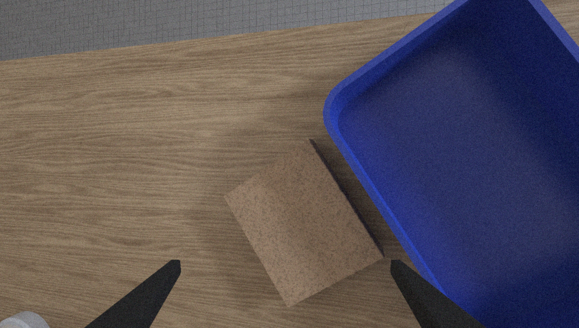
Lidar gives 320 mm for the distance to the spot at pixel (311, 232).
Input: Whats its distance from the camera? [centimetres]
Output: The stated value is 32 centimeters.
